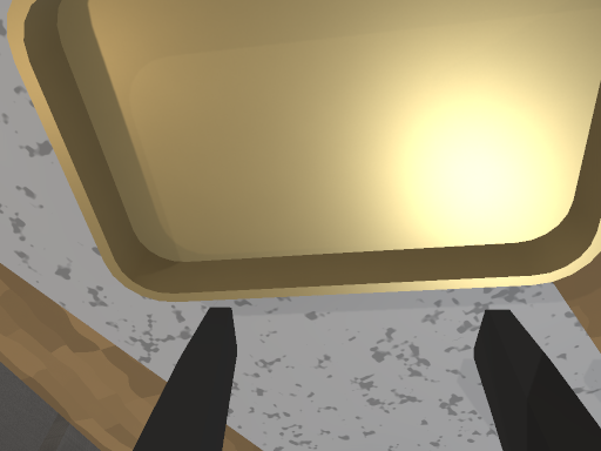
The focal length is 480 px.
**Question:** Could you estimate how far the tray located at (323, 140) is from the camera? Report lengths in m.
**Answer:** About 0.182 meters from the camera.

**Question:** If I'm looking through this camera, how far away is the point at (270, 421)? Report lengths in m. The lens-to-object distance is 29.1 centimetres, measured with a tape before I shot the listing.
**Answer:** 0.291 meters from the camera.

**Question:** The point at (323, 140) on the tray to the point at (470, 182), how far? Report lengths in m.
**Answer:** It comes to 0.06 meters.

